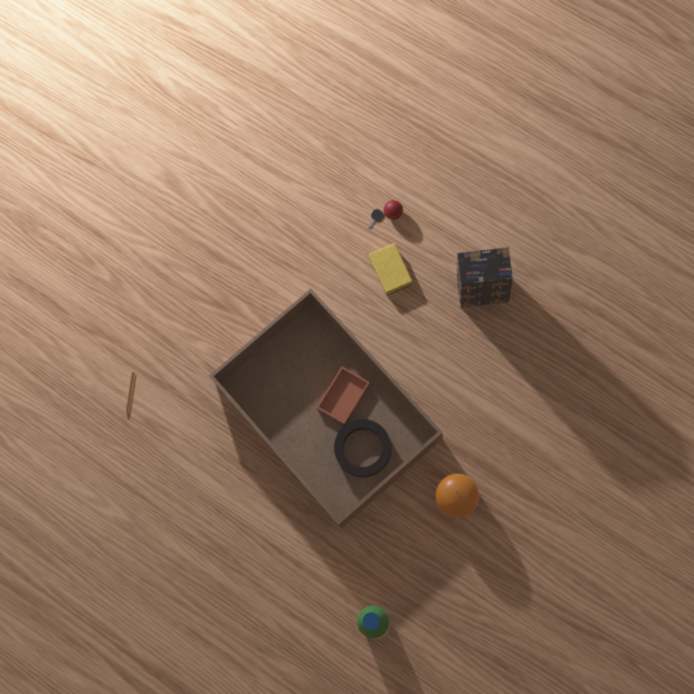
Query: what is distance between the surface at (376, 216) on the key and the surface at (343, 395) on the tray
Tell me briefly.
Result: 1.2 ft or so.
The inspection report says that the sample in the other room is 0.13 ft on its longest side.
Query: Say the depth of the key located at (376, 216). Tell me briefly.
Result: About 8.5 ft.
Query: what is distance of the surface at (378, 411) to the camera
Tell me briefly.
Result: Around 8.2 ft.
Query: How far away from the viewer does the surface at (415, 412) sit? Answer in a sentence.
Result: The camera is 8.2 ft from the surface at (415, 412).
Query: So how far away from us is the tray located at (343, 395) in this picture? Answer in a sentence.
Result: I'd estimate 8.2 ft.
